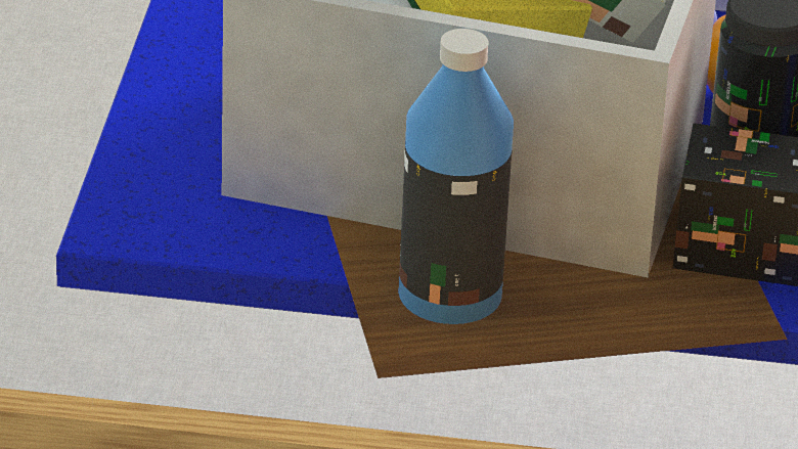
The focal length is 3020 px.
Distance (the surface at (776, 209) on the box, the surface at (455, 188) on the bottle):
0.2m
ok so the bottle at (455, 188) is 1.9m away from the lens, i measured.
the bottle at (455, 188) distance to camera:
1.9m
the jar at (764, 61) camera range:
2m
